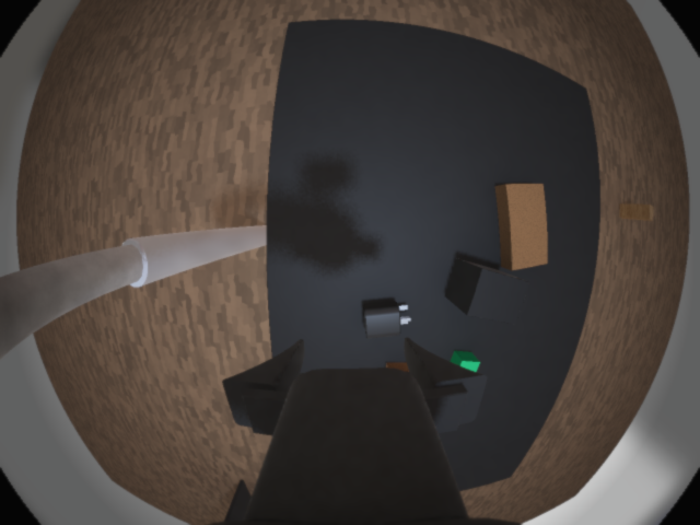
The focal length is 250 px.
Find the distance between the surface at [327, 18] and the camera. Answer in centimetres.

90.9 centimetres

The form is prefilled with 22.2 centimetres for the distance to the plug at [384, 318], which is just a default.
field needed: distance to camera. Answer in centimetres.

32.3 centimetres

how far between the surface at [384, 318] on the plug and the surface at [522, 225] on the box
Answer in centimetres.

24.3 centimetres

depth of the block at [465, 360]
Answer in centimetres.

34.1 centimetres

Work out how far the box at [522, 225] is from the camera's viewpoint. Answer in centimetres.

30.6 centimetres

